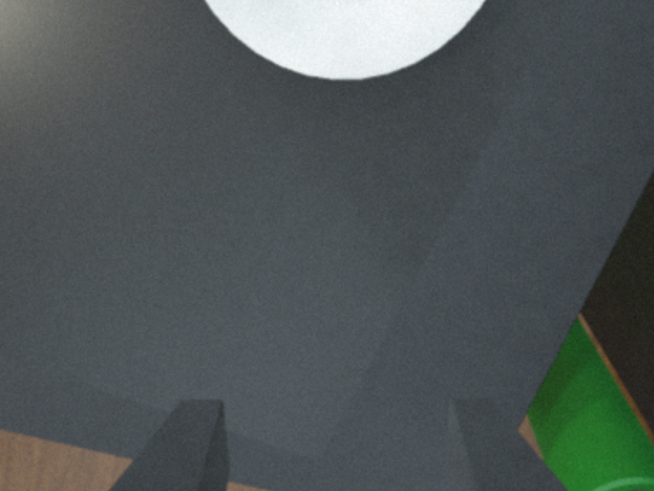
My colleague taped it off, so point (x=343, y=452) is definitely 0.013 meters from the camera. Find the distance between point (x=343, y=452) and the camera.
I think there's been a mix-up: it looks like 0.518 meters, not 0.013 meters.
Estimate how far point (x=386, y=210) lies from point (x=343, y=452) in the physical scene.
0.204 meters
